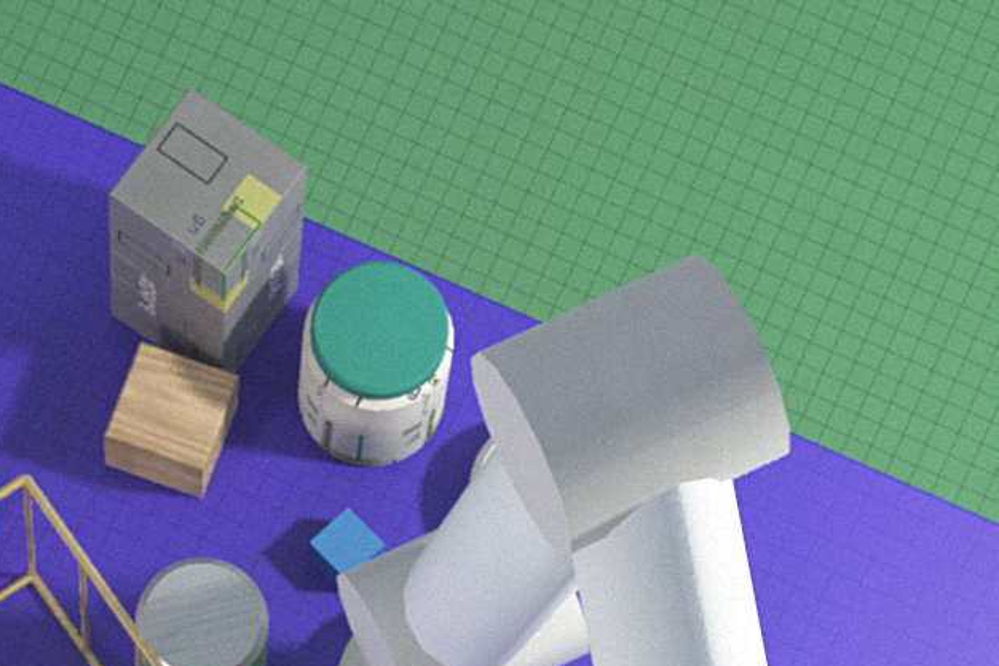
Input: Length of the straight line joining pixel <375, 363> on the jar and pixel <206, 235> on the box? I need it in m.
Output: 0.12 meters
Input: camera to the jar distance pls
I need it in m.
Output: 2.83 meters
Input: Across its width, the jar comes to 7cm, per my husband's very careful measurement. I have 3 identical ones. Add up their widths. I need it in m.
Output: 0.21 meters
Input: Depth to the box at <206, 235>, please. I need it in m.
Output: 2.65 meters
